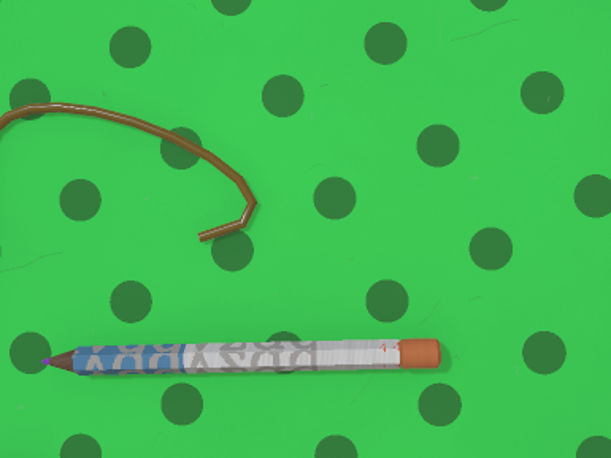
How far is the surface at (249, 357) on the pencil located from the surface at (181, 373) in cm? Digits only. 2.2
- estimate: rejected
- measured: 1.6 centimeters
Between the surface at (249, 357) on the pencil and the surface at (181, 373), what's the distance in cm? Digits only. 1.6
